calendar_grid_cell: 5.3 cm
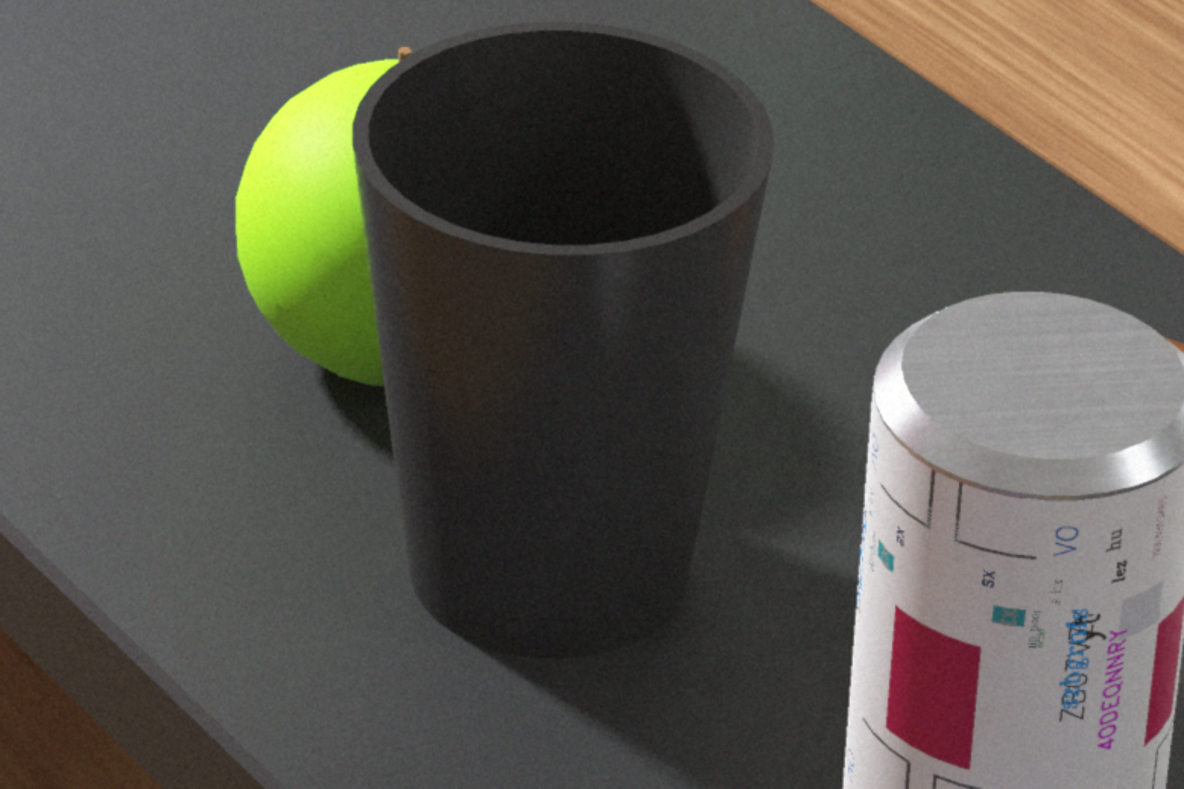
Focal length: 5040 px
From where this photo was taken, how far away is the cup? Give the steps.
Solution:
Real size ≈ 6.7 cm
Endpoints: (374, 303), (729, 373)
Size in pixels = sqrt((729 - 374)^2 + (373 - 303)^2) = 362 px
Distance from the camera = focal length * real size / size in pixels = 5040 * 6.7 / 362 = 93.3 cm
